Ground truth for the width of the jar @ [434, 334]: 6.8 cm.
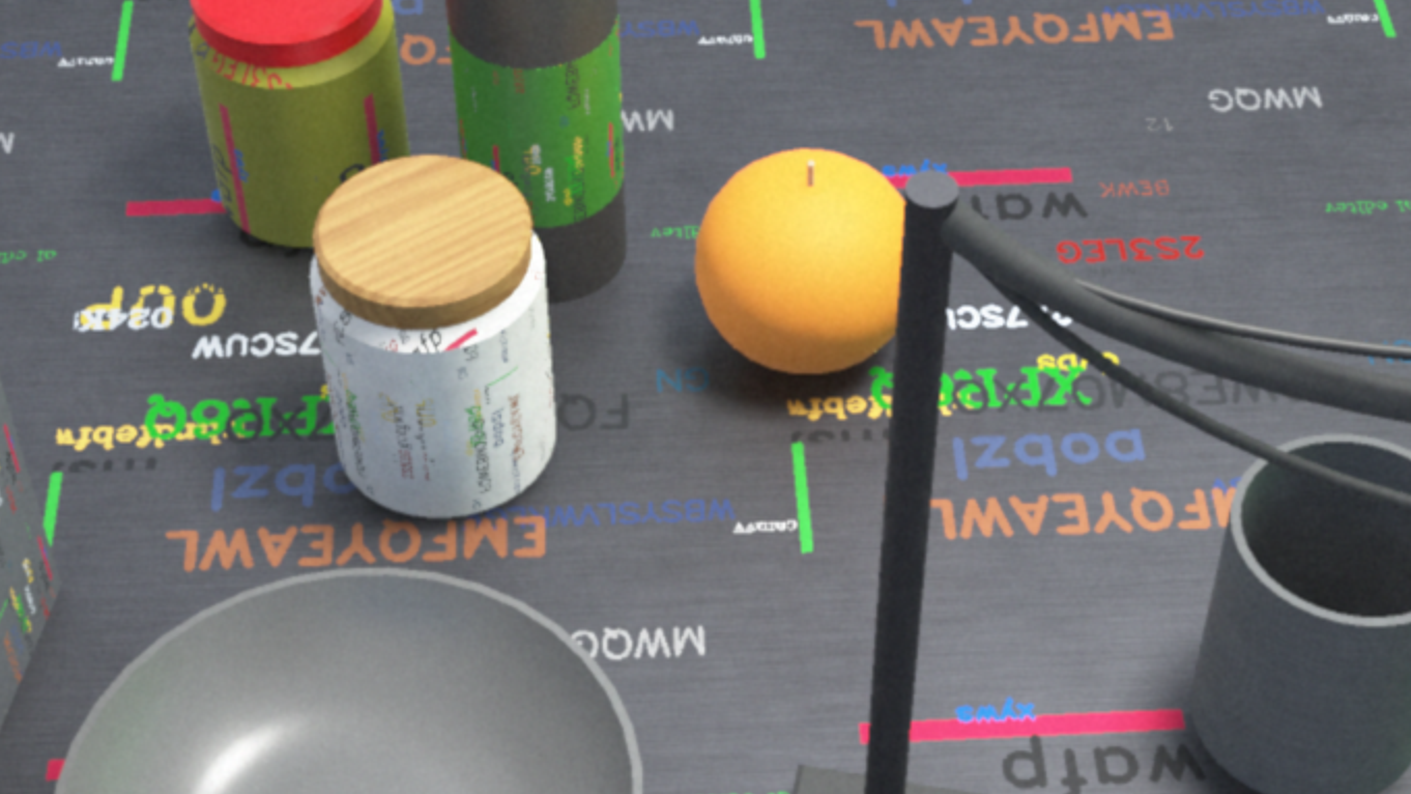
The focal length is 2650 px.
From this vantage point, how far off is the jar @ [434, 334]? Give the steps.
True size = 6.8 cm (as stated)
Endpoints: (322, 344), (547, 327)
Size in the image = sqrt((547 - 322)**2 + (344 - 327)**2) = 226 px
Distance = focal length * true size / size in the image = 2650 * 6.8 / 226 = 79.7 cm
